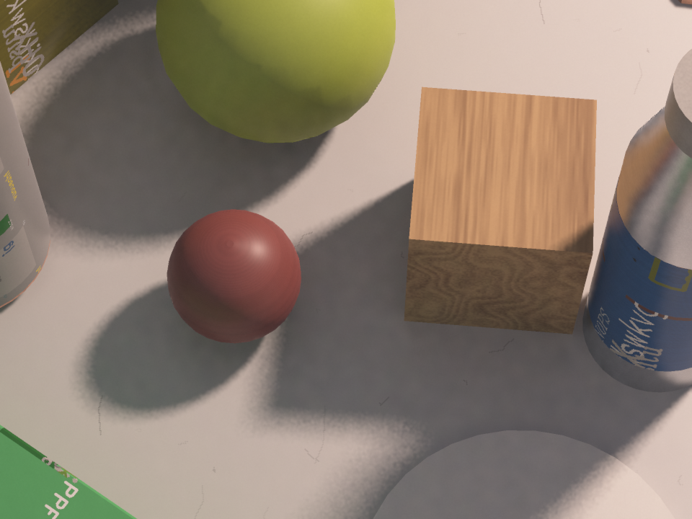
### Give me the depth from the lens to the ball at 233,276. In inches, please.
About 19.6 in.

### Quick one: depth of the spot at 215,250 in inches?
About 19.7 in.

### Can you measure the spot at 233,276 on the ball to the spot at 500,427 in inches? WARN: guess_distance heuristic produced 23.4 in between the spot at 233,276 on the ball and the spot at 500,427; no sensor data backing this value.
About 3.6 in.

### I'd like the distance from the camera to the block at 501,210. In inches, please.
About 19.4 in.

